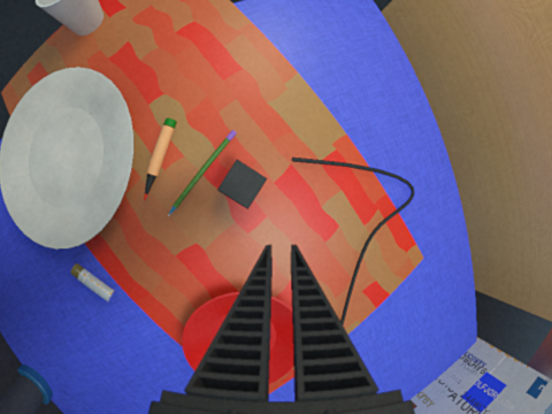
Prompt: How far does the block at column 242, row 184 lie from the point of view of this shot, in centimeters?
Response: 27.2

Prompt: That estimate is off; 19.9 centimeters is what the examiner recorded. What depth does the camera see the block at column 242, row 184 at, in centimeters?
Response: 19.9

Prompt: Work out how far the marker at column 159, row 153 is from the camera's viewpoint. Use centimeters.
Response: 20.1

